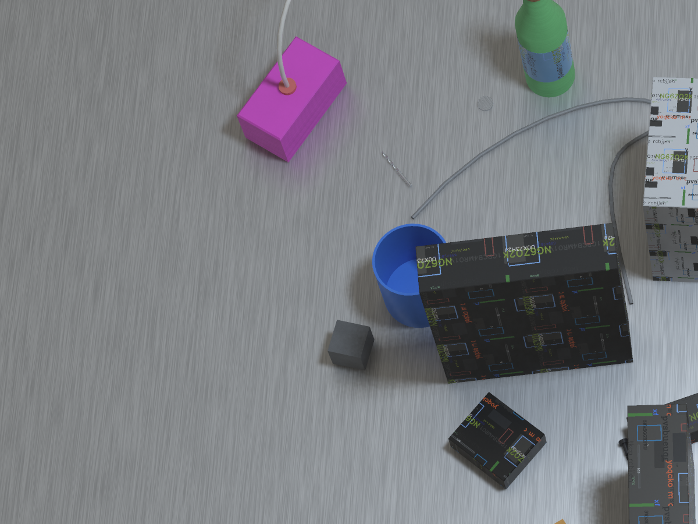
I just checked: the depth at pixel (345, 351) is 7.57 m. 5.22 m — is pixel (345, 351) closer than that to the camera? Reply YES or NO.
NO

